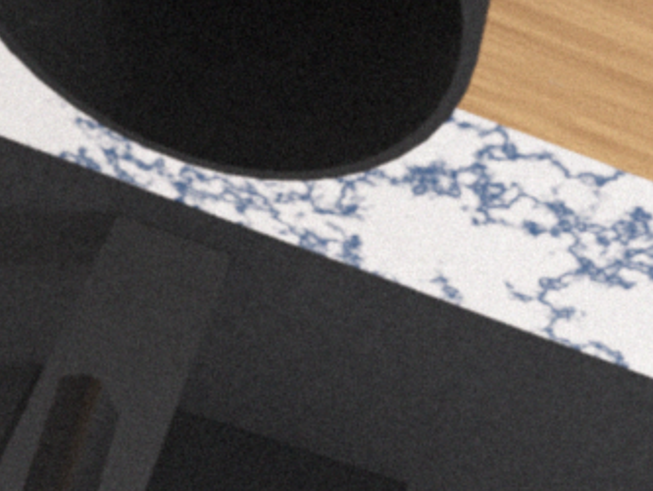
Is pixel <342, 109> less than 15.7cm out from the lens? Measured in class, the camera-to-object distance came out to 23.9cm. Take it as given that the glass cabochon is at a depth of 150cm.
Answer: nope
